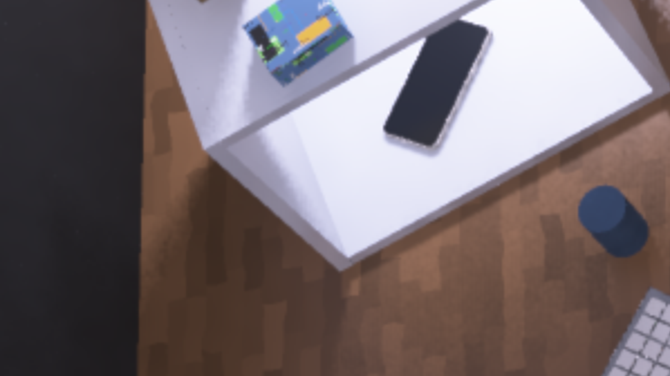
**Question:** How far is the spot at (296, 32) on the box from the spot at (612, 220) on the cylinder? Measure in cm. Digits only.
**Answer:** 36

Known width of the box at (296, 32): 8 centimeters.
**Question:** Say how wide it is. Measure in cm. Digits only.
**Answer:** 8

